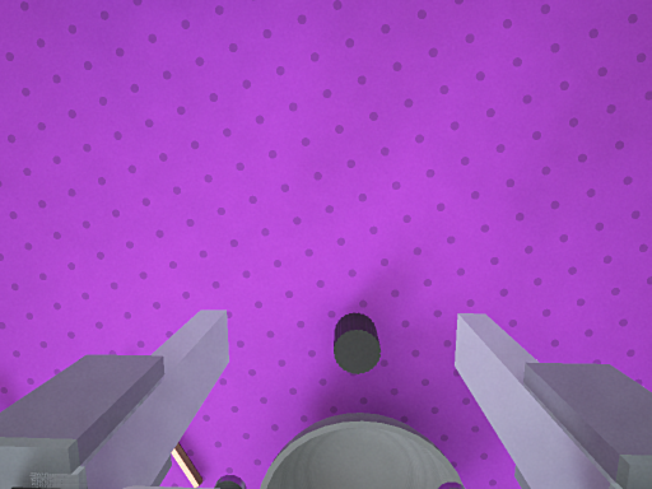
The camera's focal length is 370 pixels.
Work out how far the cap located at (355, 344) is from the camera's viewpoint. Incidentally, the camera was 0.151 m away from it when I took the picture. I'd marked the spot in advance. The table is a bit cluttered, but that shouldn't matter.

That's given as 0.151 m.

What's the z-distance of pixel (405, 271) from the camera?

That's 0.166 m.

